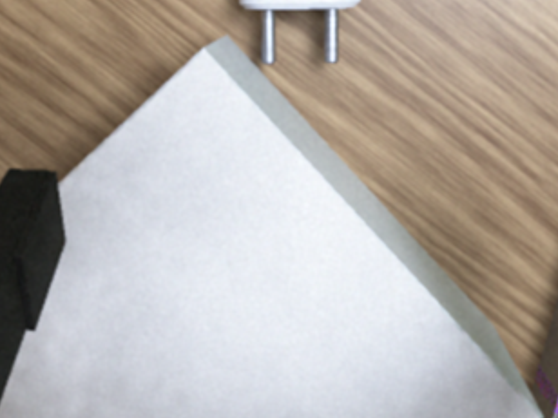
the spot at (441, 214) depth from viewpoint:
23.8 cm
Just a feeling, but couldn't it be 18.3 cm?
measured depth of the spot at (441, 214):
23.8 cm
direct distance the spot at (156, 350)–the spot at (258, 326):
2.9 cm
